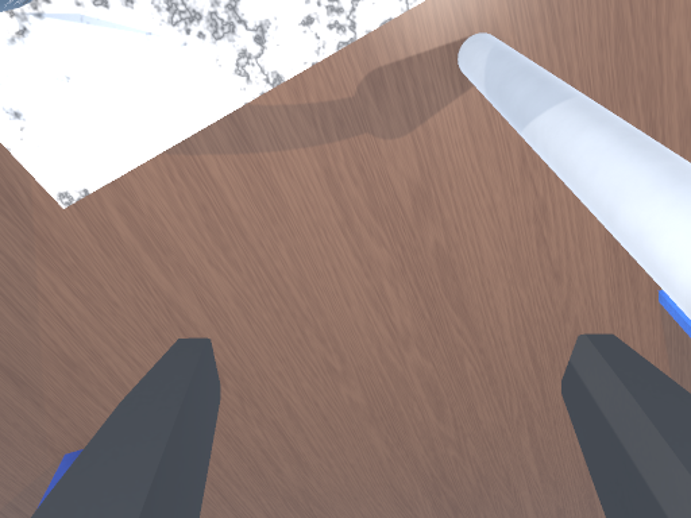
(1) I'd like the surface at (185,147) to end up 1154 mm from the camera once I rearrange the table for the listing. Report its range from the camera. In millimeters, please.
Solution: 1144
